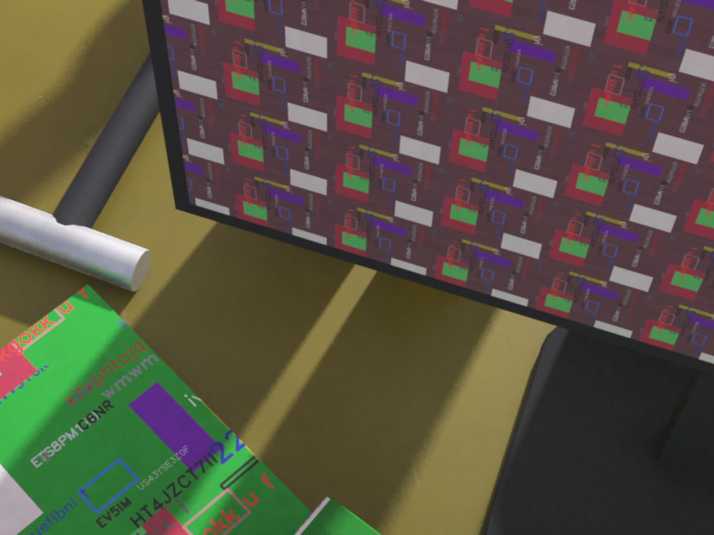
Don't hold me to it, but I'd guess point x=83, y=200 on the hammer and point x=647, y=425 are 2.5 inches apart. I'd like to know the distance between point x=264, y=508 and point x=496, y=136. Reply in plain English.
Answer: The direct distance between point x=264, y=508 and point x=496, y=136 works out to 12 inches.
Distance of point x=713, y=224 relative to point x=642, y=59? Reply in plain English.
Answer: In the real scene, point x=642, y=59 and point x=713, y=224 are separated by 4 inches, point to point.
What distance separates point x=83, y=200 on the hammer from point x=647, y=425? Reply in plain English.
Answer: Taking depth into account, point x=83, y=200 on the hammer and point x=647, y=425 are 14.4 inches apart.
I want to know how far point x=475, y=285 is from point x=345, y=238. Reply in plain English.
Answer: Point x=475, y=285 and point x=345, y=238 are 2.7 inches apart.
